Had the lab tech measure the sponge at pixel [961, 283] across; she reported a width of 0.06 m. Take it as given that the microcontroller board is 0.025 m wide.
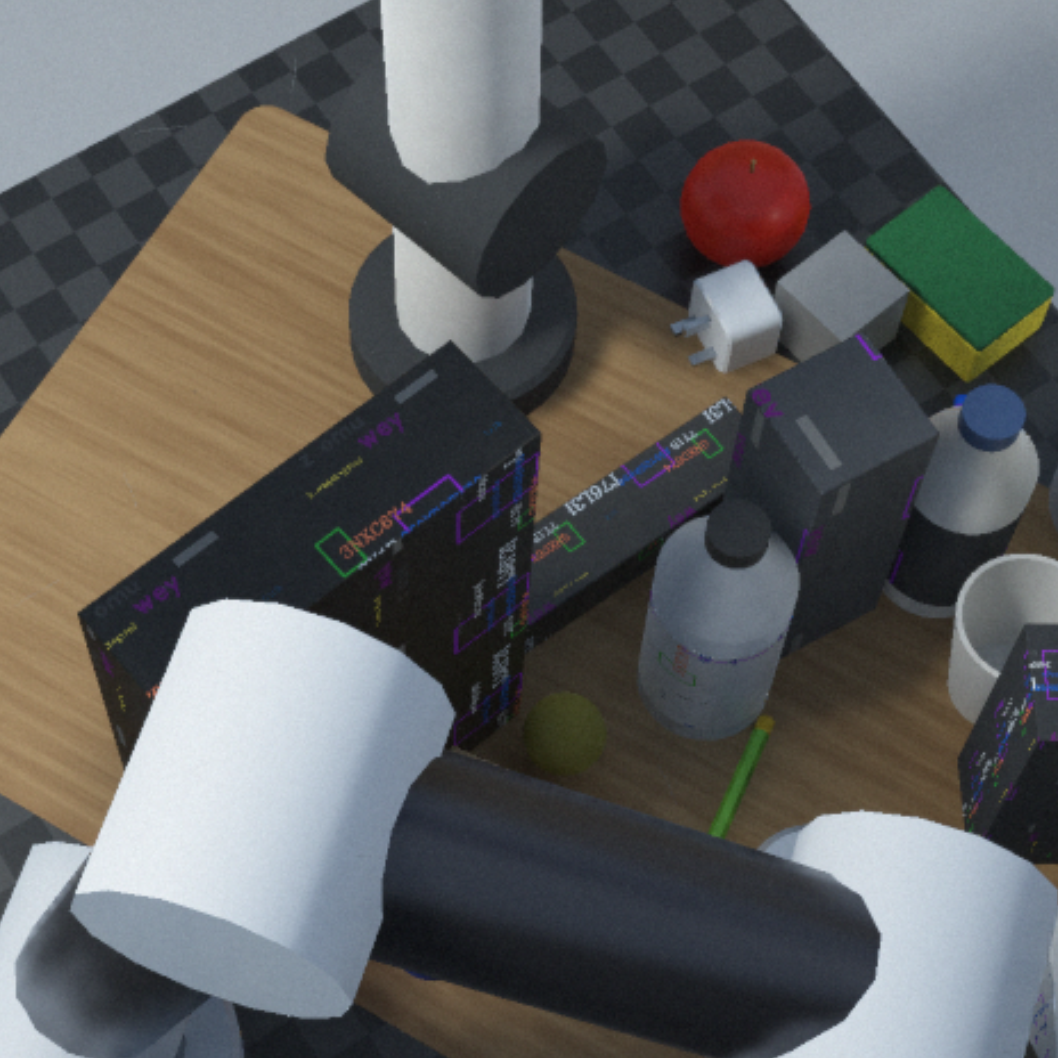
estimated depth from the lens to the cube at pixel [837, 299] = 1.24 m
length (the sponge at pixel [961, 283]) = 0.09 m
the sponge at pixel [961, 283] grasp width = 0.06 m
